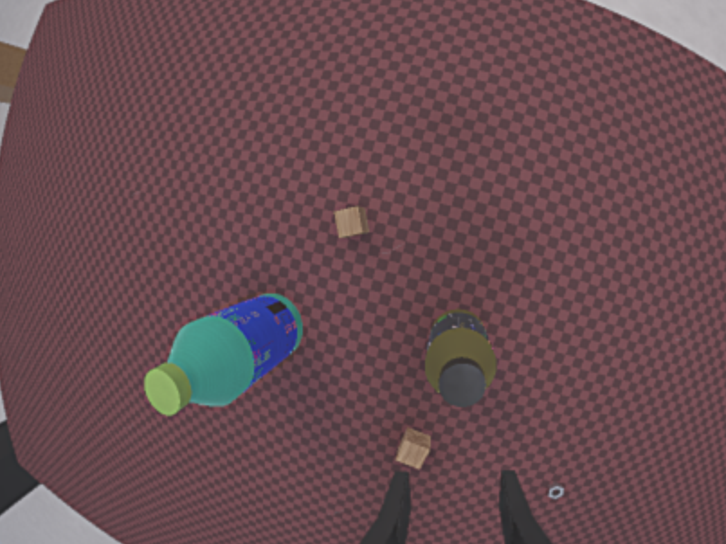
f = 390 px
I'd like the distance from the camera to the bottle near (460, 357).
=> Around 23.8 centimeters.
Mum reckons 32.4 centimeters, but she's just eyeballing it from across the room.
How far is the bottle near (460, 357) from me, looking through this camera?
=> Around 23.8 centimeters.
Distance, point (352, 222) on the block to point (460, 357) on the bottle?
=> Around 14.7 centimeters.
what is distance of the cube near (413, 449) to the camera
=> Around 33.6 centimeters.
